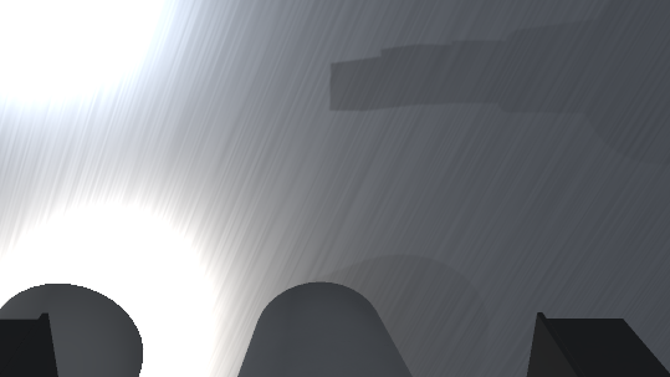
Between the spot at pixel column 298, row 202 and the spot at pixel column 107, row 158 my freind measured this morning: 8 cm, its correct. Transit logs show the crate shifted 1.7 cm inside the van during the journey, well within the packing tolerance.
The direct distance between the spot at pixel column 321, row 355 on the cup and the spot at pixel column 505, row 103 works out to 12 cm.
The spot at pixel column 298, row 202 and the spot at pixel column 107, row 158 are 8 cm apart.
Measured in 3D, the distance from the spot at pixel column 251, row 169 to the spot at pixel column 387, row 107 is 6 cm.
